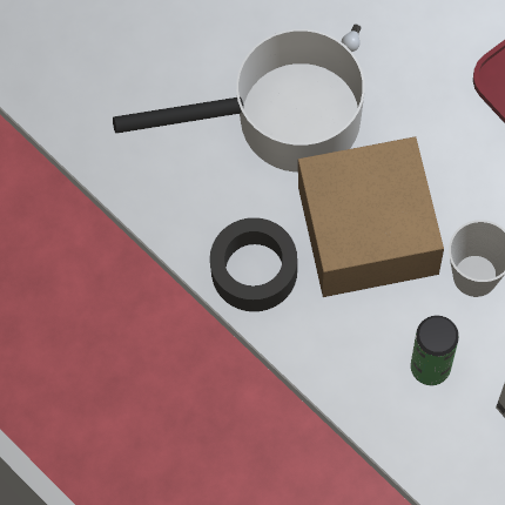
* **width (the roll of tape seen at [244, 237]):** 0.11 m
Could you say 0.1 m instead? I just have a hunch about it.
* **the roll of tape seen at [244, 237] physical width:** 0.11 m
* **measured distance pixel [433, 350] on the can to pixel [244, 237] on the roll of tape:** 0.32 m
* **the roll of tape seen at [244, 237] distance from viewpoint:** 2.41 m
